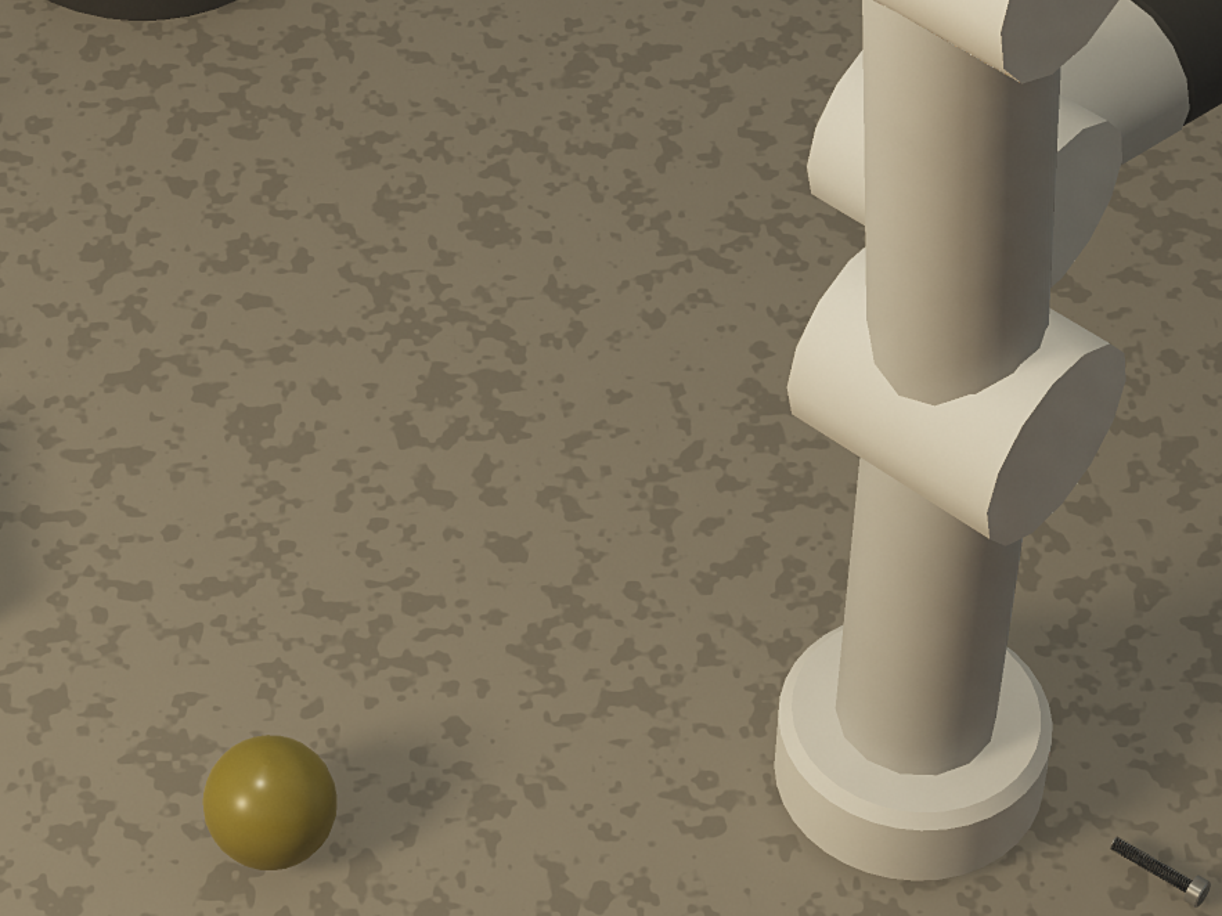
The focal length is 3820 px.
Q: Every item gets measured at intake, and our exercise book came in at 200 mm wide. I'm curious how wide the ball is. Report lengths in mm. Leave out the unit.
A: 43
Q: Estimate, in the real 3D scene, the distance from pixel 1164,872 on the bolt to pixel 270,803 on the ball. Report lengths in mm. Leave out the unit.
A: 284
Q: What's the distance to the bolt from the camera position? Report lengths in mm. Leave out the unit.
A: 1213
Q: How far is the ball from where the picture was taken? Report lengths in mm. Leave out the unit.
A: 1199
